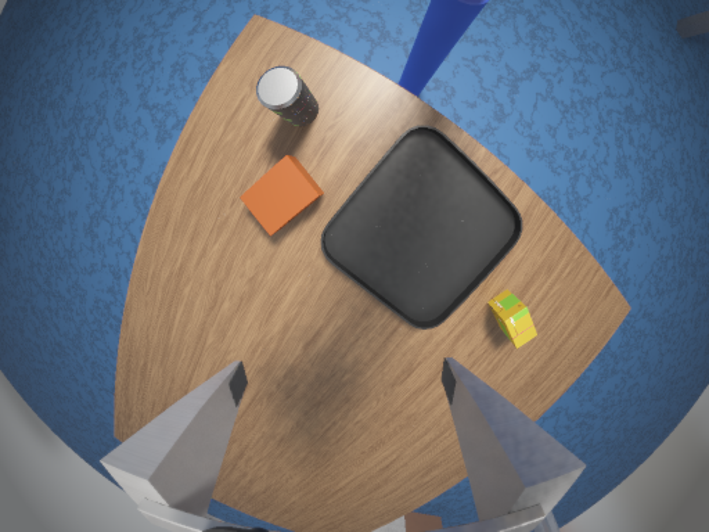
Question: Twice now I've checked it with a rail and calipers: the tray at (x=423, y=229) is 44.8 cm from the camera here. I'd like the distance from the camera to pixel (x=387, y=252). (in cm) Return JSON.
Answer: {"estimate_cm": 46.1}

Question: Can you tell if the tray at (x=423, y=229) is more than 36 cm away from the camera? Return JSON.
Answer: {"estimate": true}

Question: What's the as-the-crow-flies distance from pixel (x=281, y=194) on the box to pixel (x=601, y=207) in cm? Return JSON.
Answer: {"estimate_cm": 143.8}

